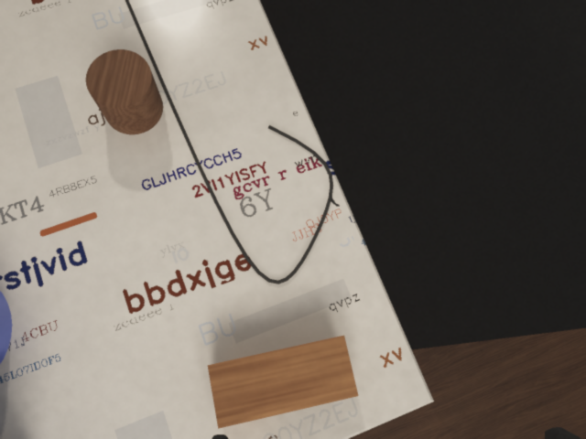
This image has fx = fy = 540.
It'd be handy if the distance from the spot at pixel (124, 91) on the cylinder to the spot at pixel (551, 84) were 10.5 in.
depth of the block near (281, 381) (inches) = 14.3
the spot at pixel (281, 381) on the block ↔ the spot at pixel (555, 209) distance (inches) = 12.2
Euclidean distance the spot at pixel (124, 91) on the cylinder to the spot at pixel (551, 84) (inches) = 13.5
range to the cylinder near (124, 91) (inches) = 15.7
